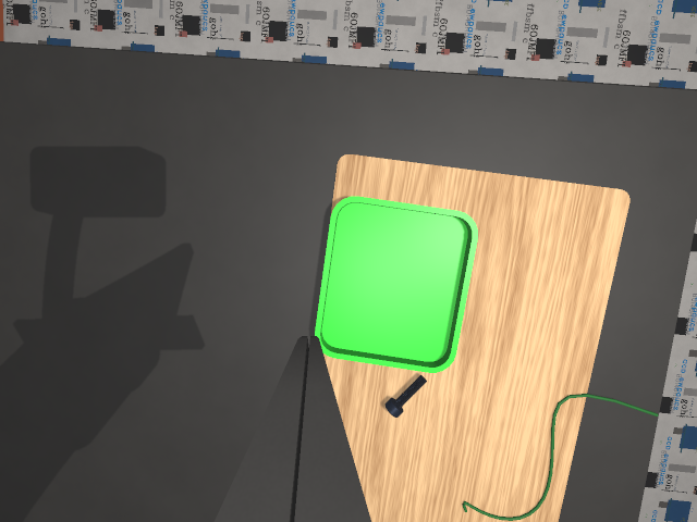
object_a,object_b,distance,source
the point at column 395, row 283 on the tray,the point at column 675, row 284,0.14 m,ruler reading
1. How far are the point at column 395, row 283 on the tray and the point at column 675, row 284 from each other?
0.14 m
